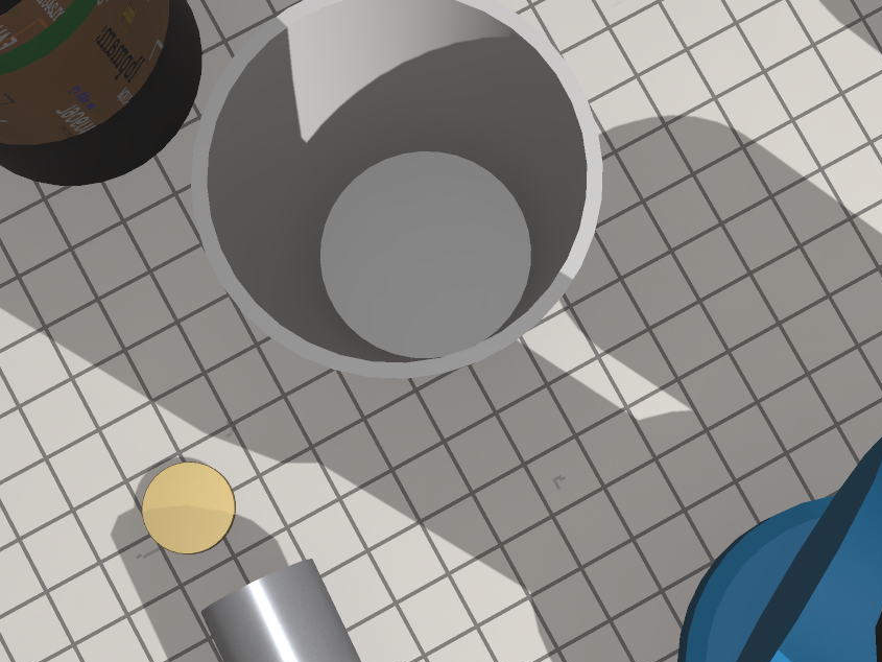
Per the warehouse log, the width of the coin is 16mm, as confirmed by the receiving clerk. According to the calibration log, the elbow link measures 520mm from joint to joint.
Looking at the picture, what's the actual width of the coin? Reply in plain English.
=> 16mm
